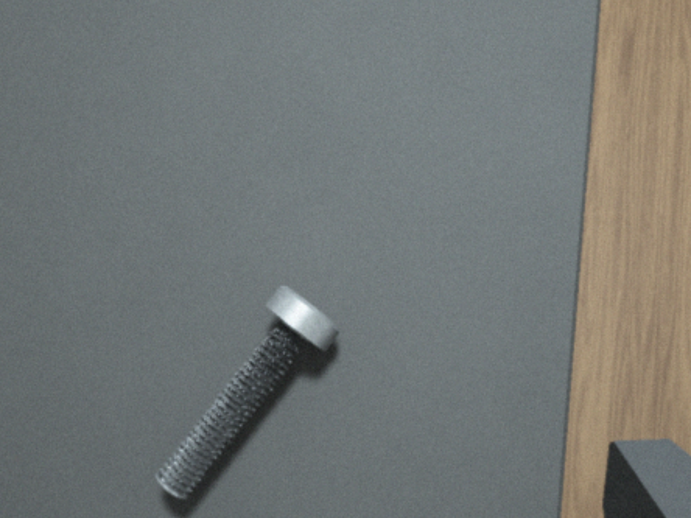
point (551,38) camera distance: 33.6 cm
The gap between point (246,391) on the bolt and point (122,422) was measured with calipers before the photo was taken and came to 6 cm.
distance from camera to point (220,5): 34 cm
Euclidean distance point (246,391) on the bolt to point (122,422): 6 cm
